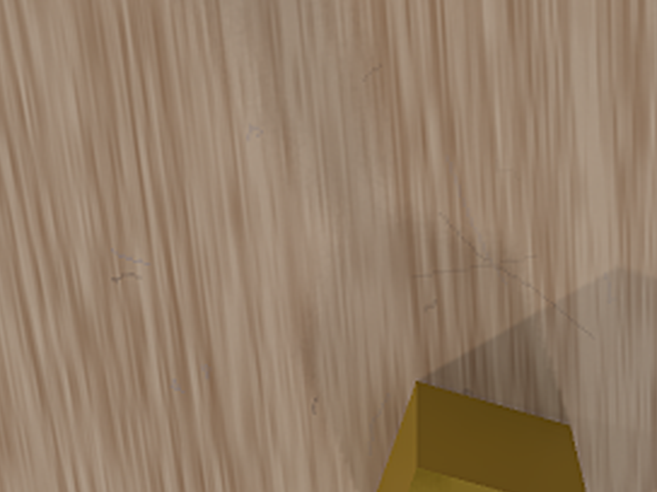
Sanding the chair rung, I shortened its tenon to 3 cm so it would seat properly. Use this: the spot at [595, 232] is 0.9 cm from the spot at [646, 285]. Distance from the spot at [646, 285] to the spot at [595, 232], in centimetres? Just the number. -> 0.9
